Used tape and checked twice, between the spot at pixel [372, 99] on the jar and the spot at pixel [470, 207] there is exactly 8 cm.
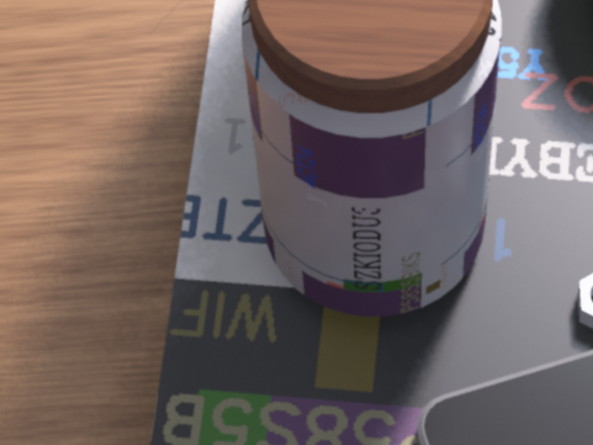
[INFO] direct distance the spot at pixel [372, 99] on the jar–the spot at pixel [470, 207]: 8 cm
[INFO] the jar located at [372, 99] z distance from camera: 51 cm
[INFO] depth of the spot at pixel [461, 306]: 62 cm
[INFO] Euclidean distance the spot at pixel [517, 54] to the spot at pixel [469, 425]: 13 cm
